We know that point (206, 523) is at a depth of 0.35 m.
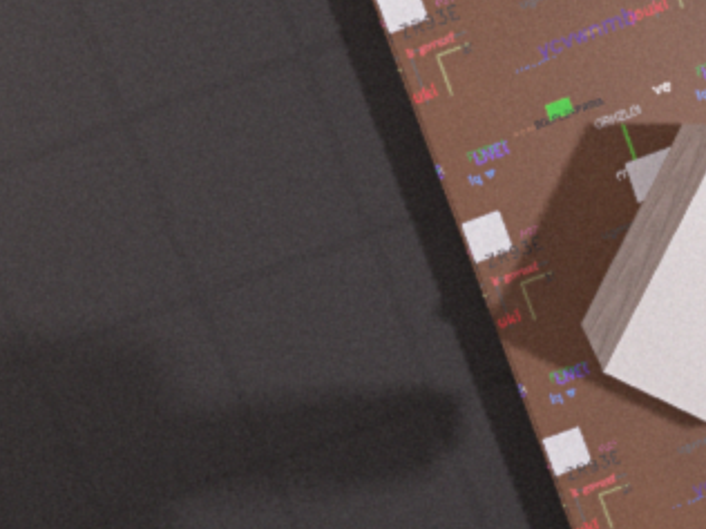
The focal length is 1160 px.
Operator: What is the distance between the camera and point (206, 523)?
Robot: 0.35 m.
